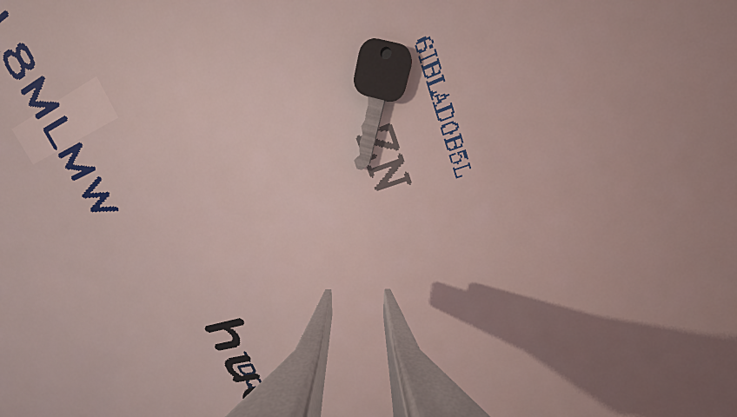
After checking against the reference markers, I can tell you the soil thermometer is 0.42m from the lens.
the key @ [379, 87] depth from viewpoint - 0.11m
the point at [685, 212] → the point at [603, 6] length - 0.07m
